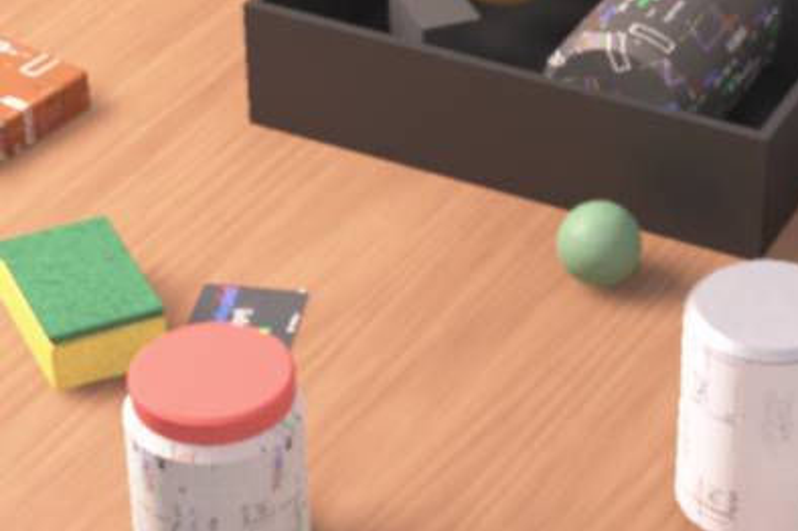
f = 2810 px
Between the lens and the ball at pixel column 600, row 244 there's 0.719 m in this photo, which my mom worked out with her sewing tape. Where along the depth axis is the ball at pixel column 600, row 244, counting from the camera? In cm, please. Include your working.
Distance = 71.9 cm (given)
No estimate is needed, so the answer is 71.9 cm.
